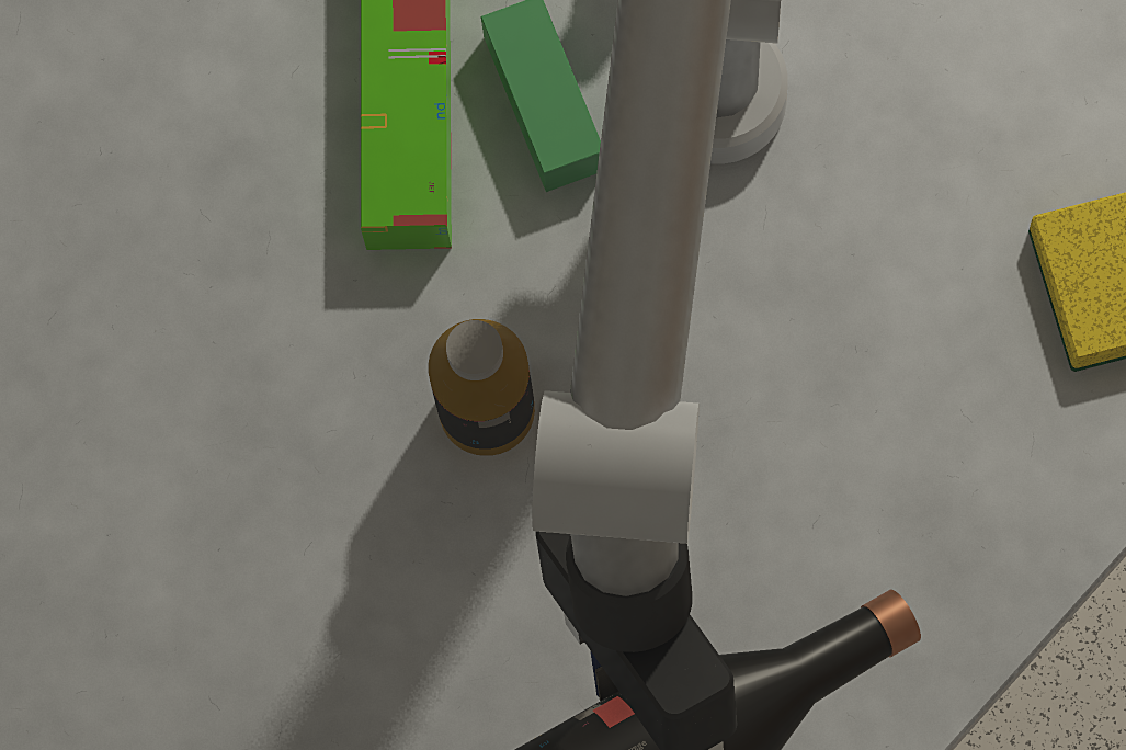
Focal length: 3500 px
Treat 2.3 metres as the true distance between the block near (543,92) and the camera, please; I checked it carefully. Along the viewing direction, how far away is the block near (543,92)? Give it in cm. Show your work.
Distance from the camera = 230.0 cm (from the question)
No estimate is needed, so the answer is 230.0 cm.
